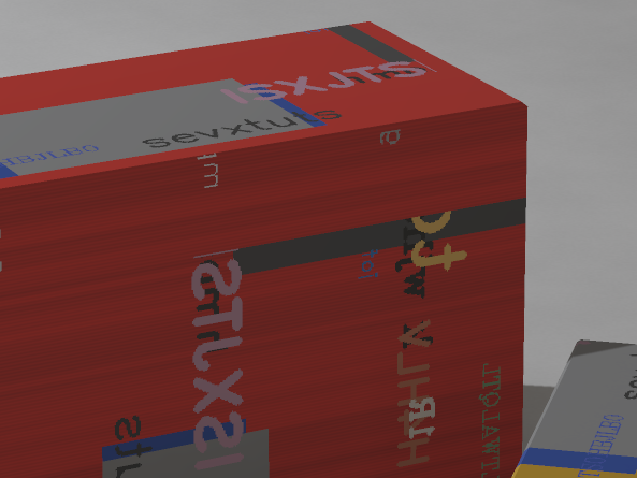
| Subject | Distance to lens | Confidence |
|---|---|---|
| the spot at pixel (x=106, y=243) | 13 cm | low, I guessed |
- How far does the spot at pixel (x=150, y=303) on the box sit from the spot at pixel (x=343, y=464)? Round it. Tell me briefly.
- Around 5 cm, point to point.
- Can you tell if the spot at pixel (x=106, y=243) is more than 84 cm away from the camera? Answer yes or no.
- no
